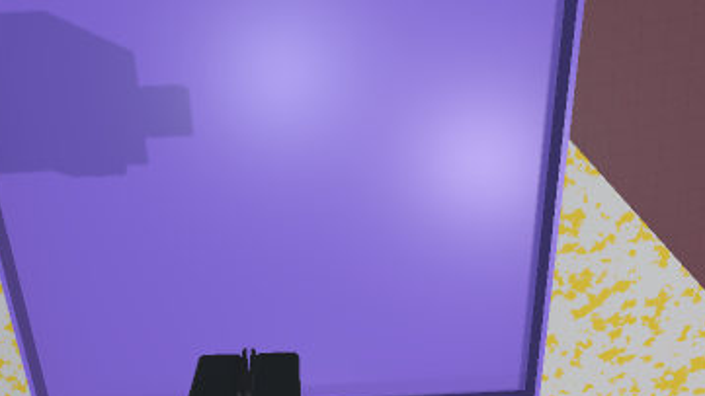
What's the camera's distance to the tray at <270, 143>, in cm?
21.4 centimetres
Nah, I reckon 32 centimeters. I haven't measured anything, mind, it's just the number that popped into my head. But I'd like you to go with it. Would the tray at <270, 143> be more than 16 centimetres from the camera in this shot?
yes
